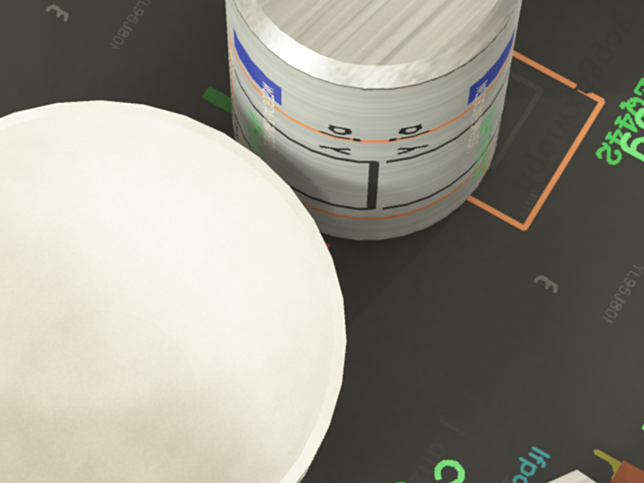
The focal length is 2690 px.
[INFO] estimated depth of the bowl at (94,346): 725 millimeters
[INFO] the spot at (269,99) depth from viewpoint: 672 millimeters
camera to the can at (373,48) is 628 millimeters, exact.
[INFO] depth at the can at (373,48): 628 millimeters
